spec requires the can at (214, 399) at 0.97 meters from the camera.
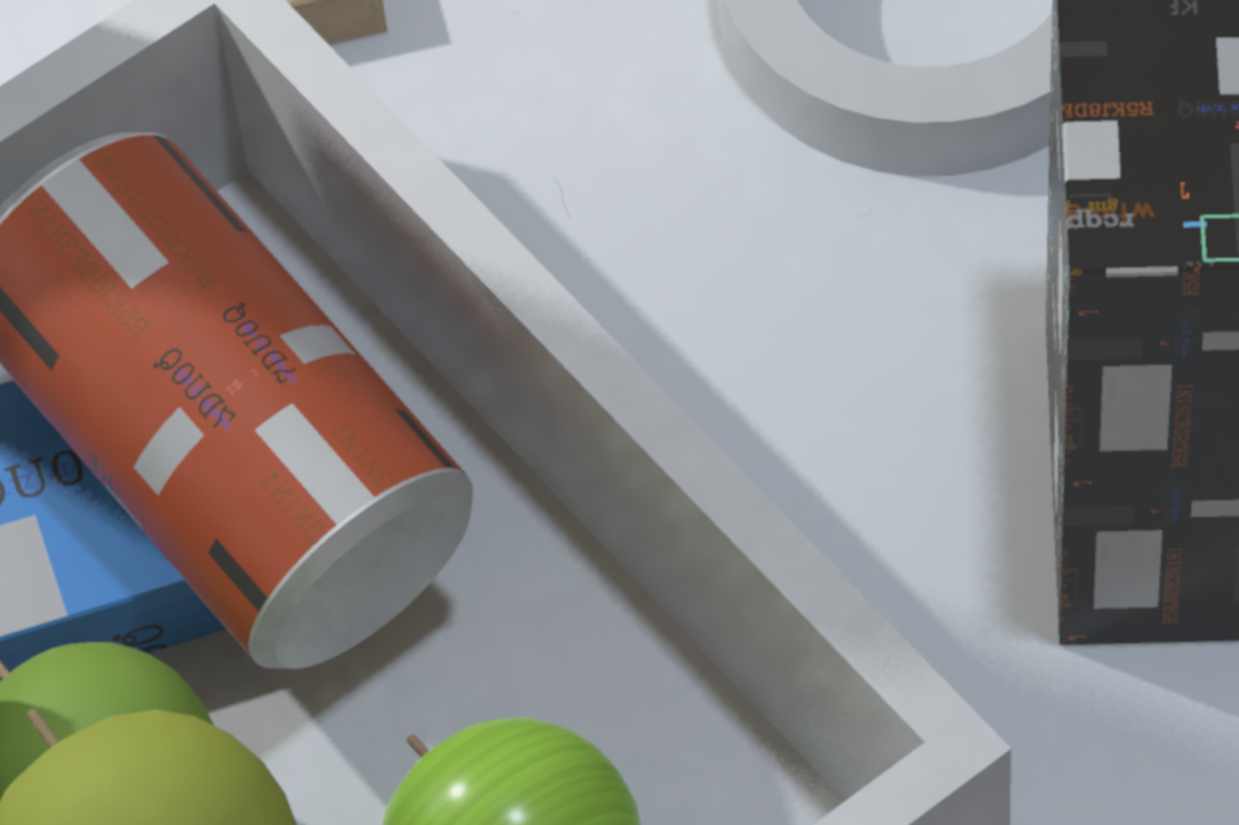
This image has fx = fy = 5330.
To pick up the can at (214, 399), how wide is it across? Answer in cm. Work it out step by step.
Depth ~ 125.1 cm
Edge pixels: (107, 487), (318, 306)
Size in pixels = sqrt((318 - 107)**2 + (487 - 306)**2) = 278 px
Actual size = depth * size in pixels / focal length = 125.1 * 278 / 5330 = 6.5 cm
